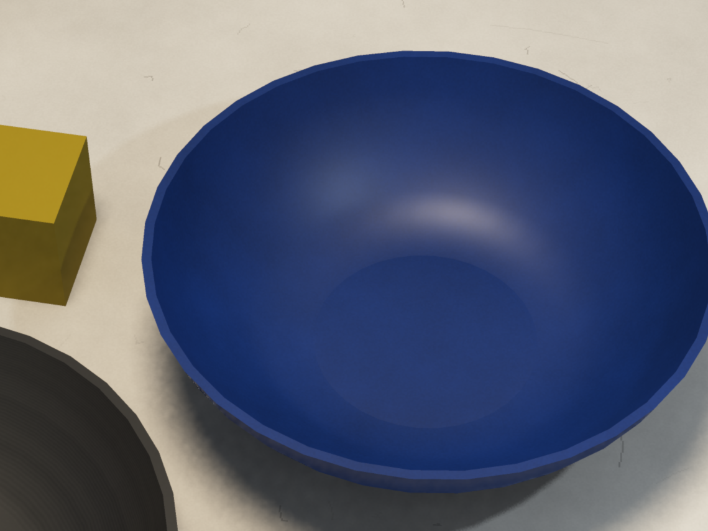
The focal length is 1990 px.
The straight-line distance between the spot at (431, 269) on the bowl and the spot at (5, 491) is 0.16 m.
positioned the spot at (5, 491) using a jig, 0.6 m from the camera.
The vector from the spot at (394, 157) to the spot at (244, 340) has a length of 0.09 m.
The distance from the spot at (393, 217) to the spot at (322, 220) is 0.025 m.
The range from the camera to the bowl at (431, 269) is 0.665 m.
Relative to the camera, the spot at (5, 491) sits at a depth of 0.6 m.
